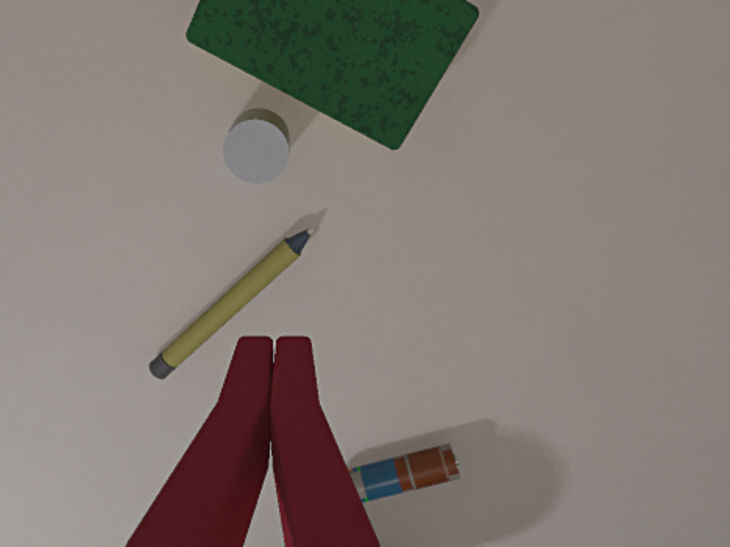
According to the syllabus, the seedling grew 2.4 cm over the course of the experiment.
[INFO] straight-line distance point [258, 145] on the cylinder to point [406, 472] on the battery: 21.9 cm
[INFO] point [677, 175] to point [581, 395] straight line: 14 cm
